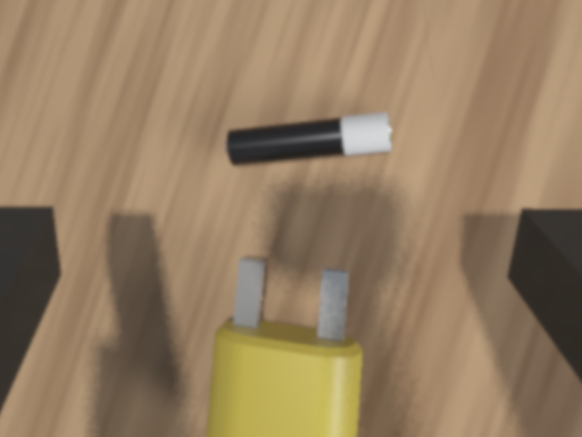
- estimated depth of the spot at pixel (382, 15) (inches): 7
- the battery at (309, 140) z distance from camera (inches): 6
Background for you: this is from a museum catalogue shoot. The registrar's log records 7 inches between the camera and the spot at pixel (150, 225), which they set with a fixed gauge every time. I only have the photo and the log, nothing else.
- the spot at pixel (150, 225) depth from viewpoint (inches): 7
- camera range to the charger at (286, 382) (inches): 6
